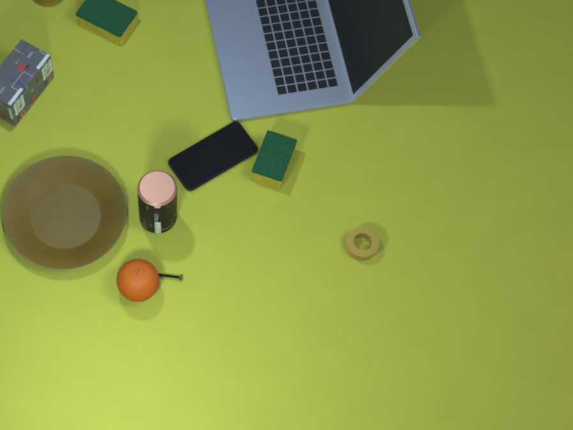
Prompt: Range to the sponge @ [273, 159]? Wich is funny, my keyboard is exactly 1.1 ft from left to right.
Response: About 6.3 ft from the camera.

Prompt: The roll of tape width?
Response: 0.2 ft or so.

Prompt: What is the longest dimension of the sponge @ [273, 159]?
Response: I make the sponge @ [273, 159] about 0.3 ft.

